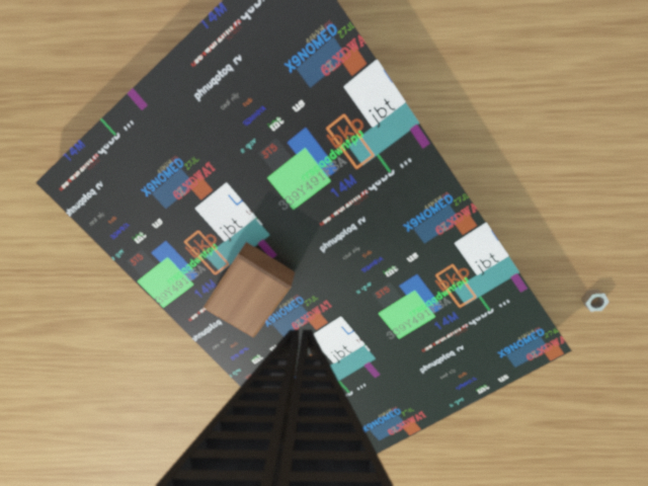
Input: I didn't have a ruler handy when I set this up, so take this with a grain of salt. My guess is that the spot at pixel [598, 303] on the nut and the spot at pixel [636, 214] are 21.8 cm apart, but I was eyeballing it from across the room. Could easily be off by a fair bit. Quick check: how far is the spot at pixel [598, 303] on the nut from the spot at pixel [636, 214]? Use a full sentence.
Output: The straight-line distance between the spot at pixel [598, 303] on the nut and the spot at pixel [636, 214] is 4.8 cm.
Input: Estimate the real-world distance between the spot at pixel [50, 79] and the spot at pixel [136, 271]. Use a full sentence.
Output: The distance from the spot at pixel [50, 79] to the spot at pixel [136, 271] is 9.5 cm.
